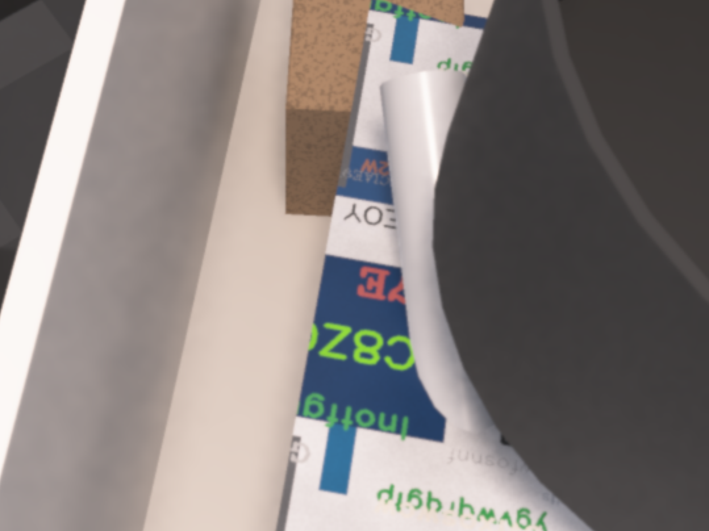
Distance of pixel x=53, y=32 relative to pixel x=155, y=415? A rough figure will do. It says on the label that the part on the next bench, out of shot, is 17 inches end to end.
7 inches
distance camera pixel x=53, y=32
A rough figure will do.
24 inches
